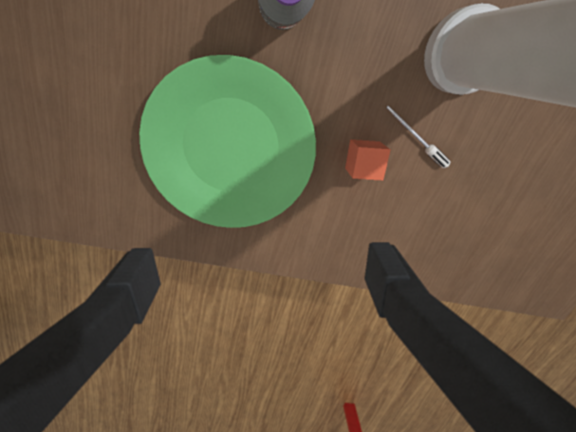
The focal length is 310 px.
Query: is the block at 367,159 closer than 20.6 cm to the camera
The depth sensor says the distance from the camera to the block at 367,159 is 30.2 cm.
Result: no
